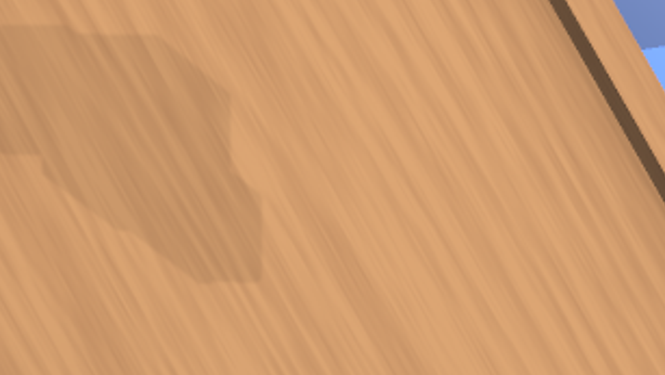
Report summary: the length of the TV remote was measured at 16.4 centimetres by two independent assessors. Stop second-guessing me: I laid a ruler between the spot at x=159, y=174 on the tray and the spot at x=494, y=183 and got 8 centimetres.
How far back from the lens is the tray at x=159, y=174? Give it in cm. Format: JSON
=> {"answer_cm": 25.8}
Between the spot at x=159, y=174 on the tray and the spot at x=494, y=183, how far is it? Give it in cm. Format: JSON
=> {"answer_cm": 8}
